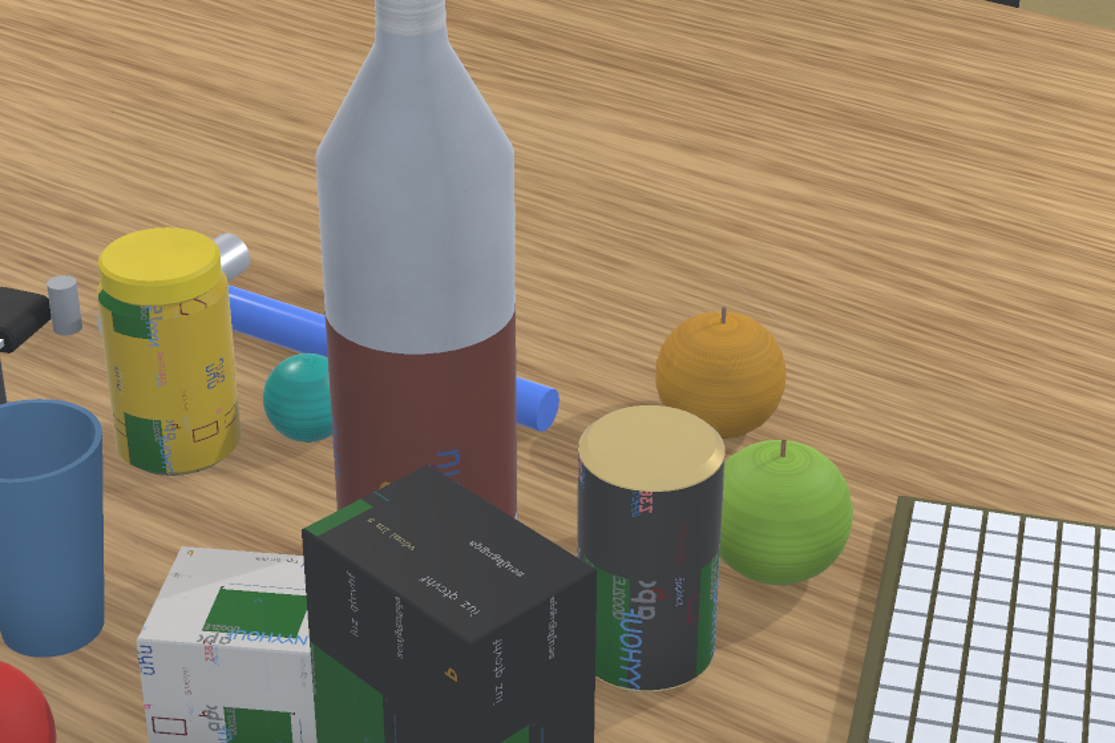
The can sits 0.918 m from the camera.
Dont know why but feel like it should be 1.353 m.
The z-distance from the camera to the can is 0.918 m.
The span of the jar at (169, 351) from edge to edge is 0.066 m.
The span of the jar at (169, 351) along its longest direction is 0.131 m.
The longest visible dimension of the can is 0.133 m.
